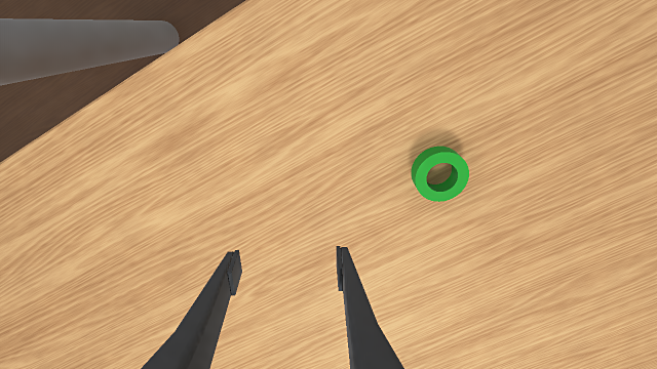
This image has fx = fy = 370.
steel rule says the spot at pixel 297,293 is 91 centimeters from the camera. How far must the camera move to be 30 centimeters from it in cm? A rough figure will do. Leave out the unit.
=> 61
